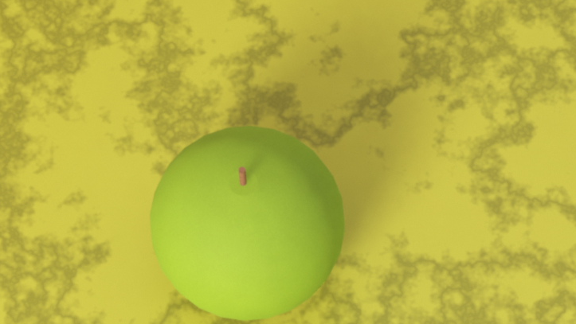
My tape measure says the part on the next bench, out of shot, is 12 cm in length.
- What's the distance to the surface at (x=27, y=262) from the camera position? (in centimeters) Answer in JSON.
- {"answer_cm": 116}
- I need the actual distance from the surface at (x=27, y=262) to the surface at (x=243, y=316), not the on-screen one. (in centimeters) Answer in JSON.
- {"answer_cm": 9.5}
